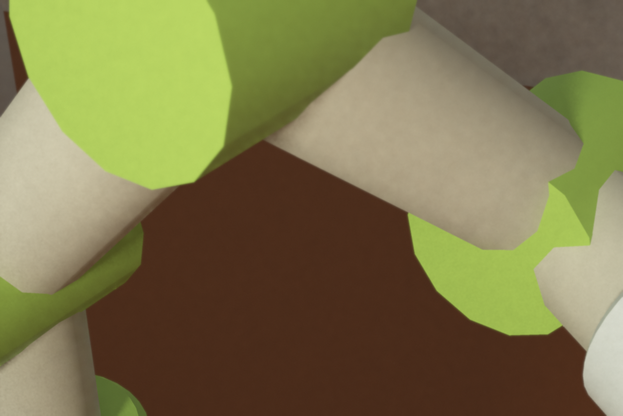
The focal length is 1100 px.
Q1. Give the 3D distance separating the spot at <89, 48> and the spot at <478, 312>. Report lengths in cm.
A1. 19.7 cm

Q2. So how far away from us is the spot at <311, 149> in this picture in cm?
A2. 30.8 cm

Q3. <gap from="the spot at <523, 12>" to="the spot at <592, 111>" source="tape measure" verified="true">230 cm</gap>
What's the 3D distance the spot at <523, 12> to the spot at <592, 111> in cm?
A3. 230 cm

